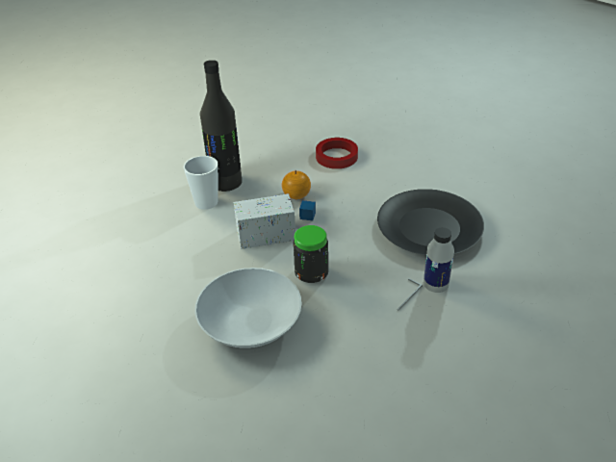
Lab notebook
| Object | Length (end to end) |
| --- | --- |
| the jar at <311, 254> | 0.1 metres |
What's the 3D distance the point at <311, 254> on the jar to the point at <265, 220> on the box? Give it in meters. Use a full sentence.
A string stretched from the point at <311, 254> on the jar to the point at <265, 220> on the box would measure 0.14 metres.
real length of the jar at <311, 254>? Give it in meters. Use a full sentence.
The overall length of the jar at <311, 254> works out to 0.1 metres.
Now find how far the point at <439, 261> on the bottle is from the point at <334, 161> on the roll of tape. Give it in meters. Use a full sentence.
The segment joining the point at <334, 161> on the roll of tape and the point at <439, 261> on the bottle has a length of 0.42 metres.
